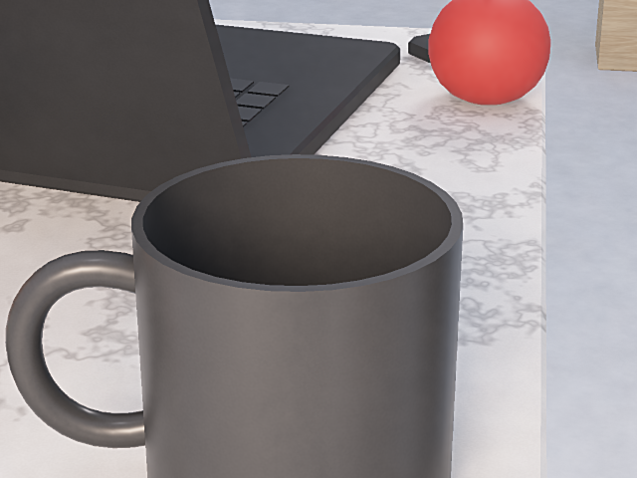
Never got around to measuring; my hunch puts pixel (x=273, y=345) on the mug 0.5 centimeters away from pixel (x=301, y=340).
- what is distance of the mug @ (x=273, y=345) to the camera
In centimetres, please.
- 32.7 centimeters
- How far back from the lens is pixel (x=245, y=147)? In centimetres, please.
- 54.4 centimeters
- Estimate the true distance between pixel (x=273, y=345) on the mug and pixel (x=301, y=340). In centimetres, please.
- 0.7 centimeters
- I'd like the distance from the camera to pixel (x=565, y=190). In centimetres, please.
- 247.1 centimeters
